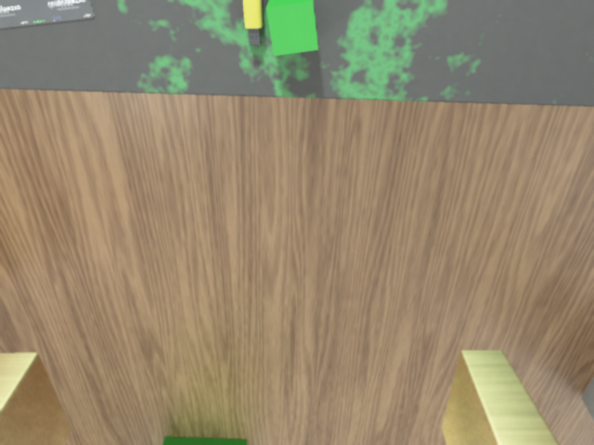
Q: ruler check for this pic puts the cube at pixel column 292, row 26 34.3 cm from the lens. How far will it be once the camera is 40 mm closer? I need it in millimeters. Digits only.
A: 303
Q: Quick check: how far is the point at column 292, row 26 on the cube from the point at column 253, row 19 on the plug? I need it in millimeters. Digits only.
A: 38
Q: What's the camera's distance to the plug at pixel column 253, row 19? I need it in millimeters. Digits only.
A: 361
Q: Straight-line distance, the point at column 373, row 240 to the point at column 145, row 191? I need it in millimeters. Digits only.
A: 640
